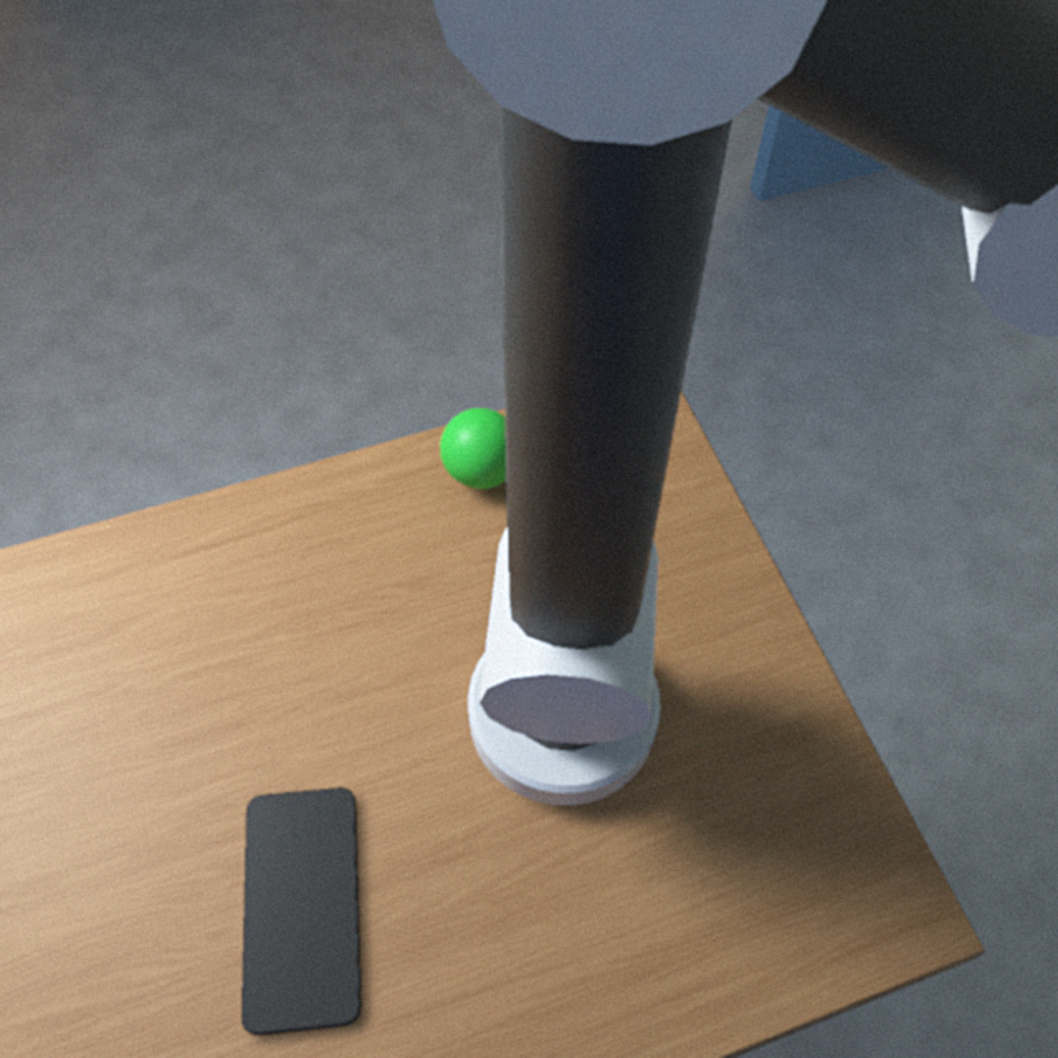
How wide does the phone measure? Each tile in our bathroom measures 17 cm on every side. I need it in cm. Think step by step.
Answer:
Depth ≈ 79.6 cm
Opposite edges: (243, 911), (357, 911)
Apparent span = 357 - 243 = 114 px
Focal length ≈ 1170 px
Actual span = depth * apparent span / focal length = 79.6 * 114 / 1170 = 7.8 cm
